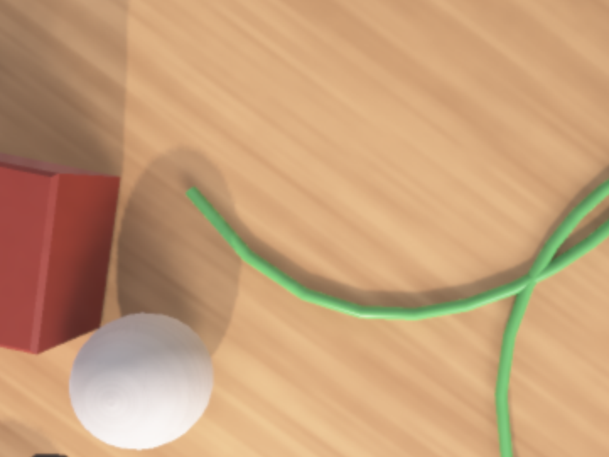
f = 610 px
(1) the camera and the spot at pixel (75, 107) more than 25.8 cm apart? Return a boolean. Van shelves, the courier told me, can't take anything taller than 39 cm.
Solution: false
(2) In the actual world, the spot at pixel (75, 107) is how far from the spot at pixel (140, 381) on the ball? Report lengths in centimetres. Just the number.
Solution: 9.3
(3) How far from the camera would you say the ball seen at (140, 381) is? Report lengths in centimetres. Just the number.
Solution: 16.9
